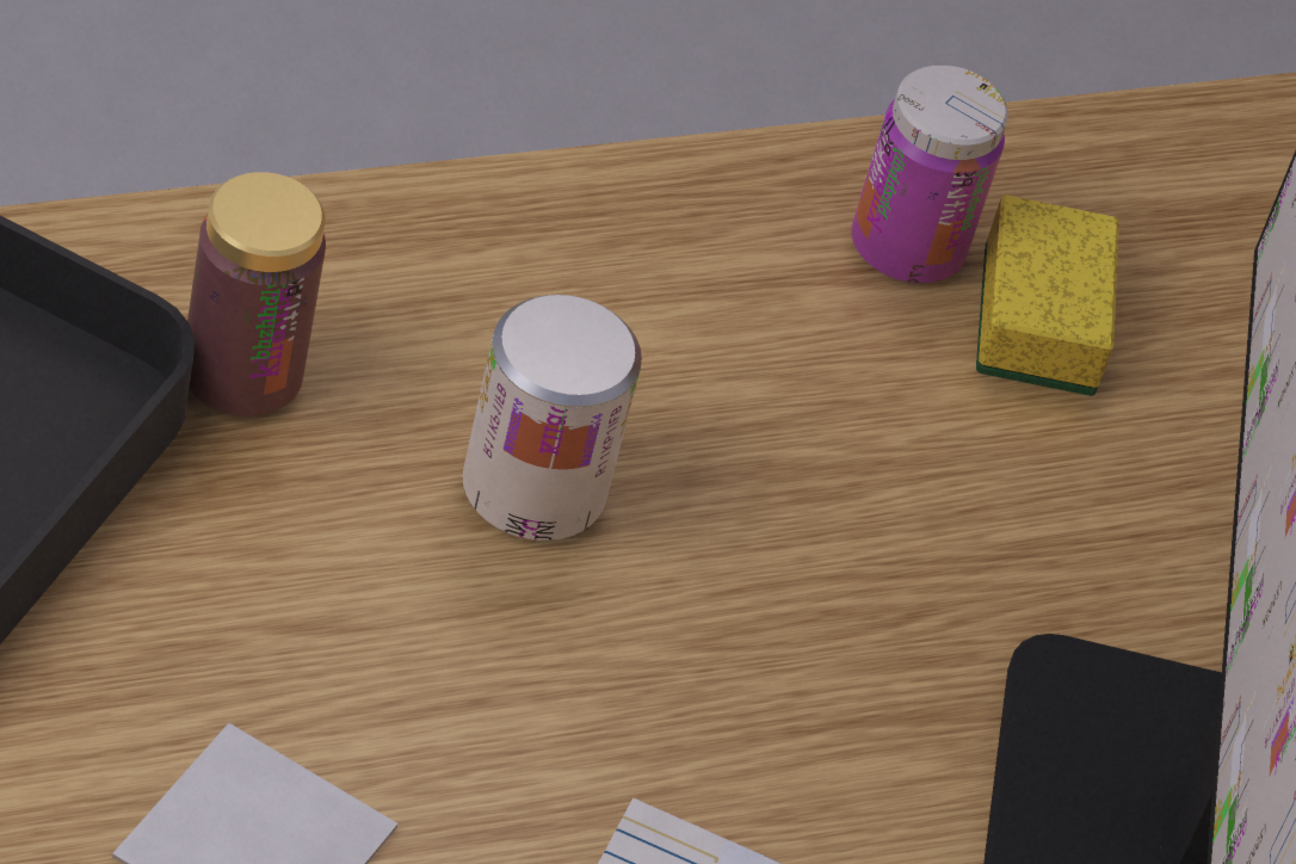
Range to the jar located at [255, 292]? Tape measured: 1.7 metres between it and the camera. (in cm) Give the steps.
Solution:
Depth: about 170.0 cm, as given
Answer: 170.0 cm
